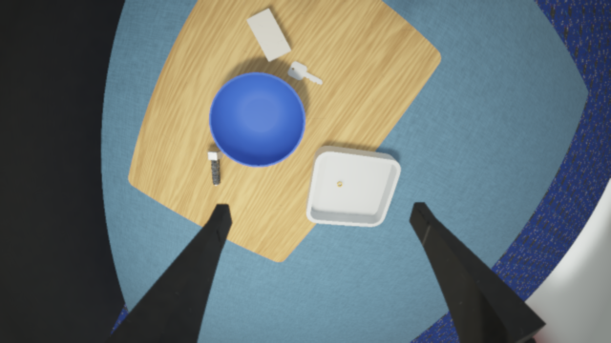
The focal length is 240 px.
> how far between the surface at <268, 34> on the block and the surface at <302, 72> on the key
About 78 millimetres apart.
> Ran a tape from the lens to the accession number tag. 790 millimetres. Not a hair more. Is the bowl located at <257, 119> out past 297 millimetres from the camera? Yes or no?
Yes
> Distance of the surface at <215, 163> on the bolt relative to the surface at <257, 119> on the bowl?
103 millimetres
